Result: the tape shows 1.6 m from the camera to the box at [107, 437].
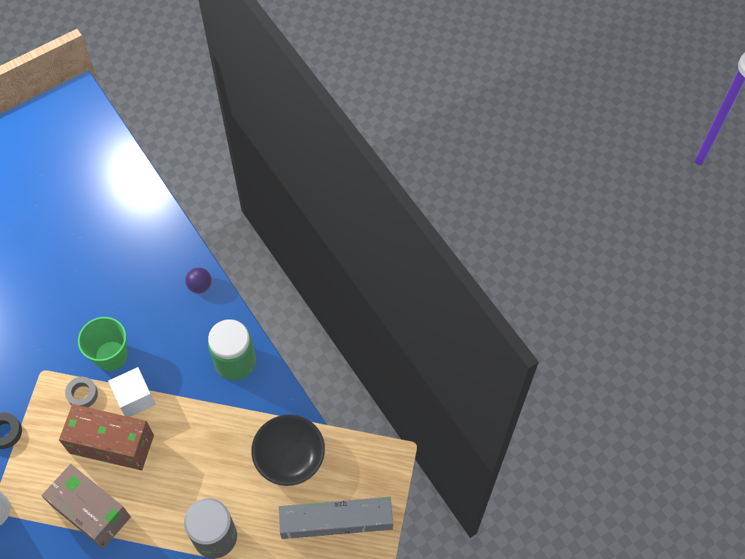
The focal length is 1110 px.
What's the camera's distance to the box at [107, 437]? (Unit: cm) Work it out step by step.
Distance ≈ 160.0 cm (given)
Answer: 160.0 cm
